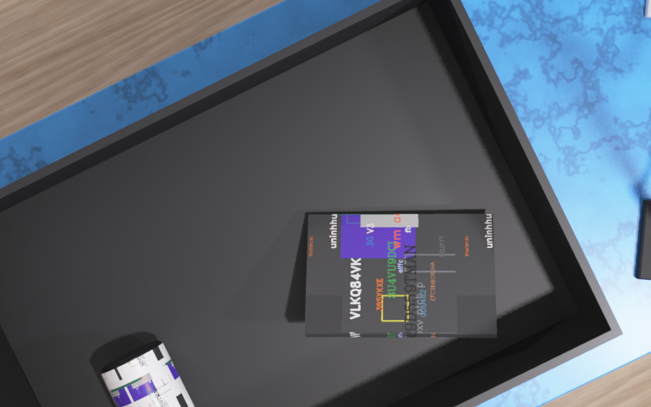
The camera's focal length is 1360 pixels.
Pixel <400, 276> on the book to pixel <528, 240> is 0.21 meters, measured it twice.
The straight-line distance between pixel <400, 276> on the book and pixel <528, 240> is 0.21 meters.
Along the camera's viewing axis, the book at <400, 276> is 1.94 meters out.
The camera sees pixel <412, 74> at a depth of 2 meters.
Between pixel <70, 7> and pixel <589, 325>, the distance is 1.51 meters.
